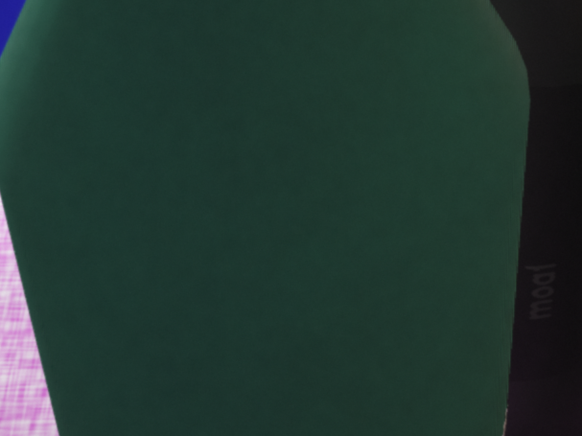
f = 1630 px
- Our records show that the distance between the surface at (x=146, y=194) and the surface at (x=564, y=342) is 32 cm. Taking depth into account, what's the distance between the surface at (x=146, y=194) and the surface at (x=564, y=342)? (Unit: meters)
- 0.32 m
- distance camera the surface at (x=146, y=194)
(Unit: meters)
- about 0.302 m
